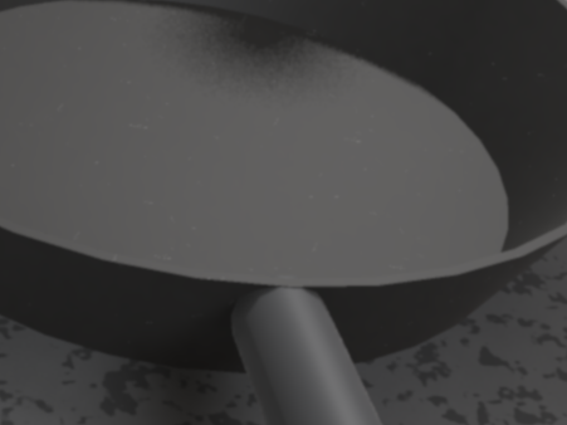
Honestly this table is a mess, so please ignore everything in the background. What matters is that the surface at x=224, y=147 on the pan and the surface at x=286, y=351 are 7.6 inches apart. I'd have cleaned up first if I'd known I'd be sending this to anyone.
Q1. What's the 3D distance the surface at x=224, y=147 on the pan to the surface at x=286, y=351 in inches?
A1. 7.6

